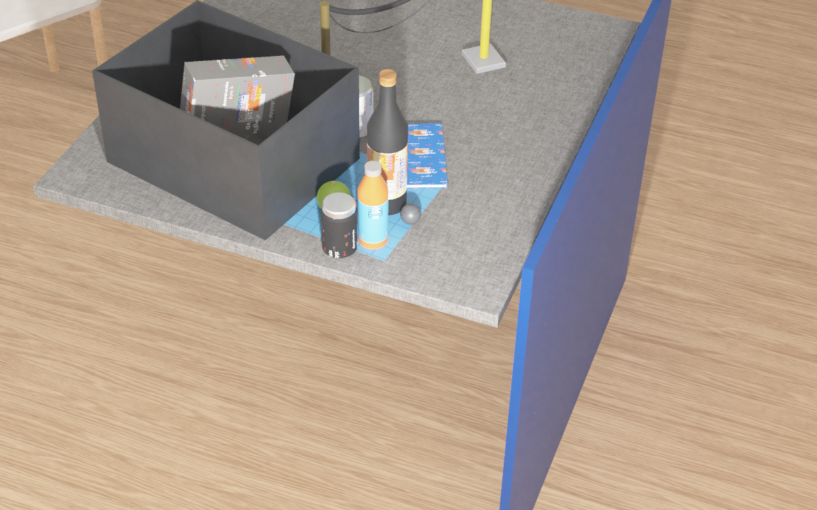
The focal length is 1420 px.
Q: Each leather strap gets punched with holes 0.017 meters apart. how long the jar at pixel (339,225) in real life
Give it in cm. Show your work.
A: Depth: about 258.8 cm
Edges: (339, 192), (339, 257)
Size in pixels = 257 - 192 = 65 px
True size = depth * size in pixels / focal length = 258.8 * 65 / 1420 = 11.8 cm
